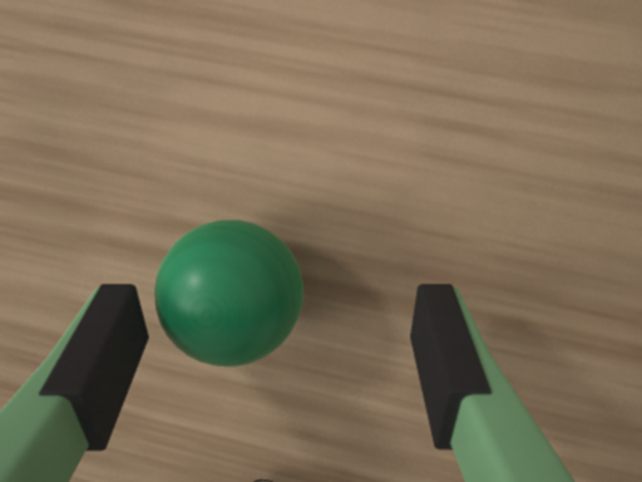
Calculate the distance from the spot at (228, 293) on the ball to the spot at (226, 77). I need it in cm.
7.3 cm
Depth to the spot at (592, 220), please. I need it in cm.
15 cm
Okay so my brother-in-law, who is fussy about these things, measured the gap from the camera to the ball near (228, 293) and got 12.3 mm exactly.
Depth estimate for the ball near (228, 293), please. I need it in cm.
It looks closer to 12.3 cm, so I'd double-check that 12.3 mm.
